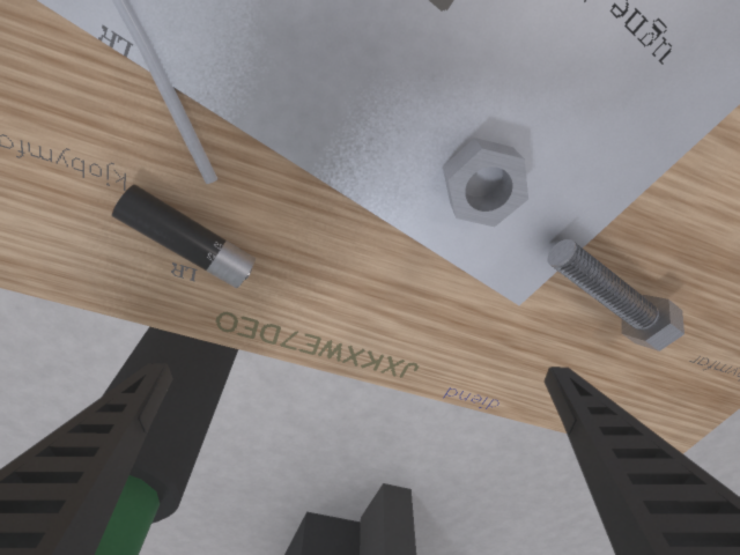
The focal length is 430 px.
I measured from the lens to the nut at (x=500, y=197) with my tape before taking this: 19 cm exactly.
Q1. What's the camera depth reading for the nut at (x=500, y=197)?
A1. The answer is 19 cm.

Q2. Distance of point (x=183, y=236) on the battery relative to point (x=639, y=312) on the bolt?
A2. I get 22.4 cm.

